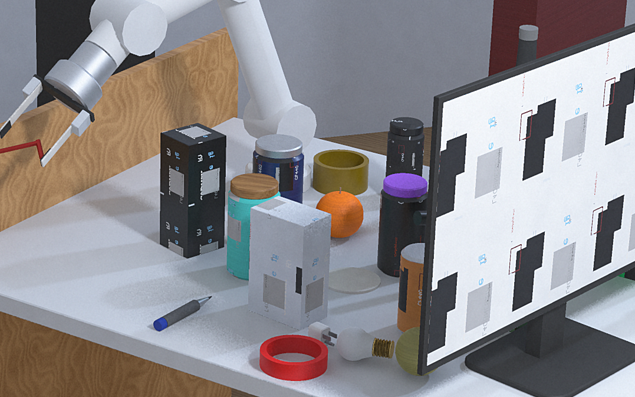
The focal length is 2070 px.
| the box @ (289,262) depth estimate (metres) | 2.92 |
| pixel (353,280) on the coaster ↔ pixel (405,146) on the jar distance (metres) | 0.34 |
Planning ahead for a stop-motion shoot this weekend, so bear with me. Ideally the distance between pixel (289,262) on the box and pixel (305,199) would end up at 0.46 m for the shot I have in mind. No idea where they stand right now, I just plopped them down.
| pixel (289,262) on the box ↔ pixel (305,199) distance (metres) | 0.49 |
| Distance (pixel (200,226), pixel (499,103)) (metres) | 0.71 |
